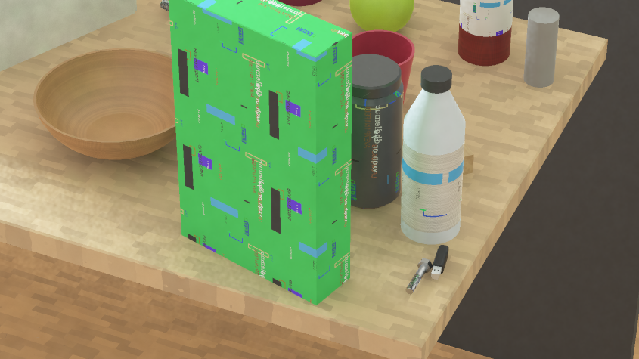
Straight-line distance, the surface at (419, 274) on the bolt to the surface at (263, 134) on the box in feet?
0.7 ft
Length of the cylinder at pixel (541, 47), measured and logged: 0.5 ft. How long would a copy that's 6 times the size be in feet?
3 ft
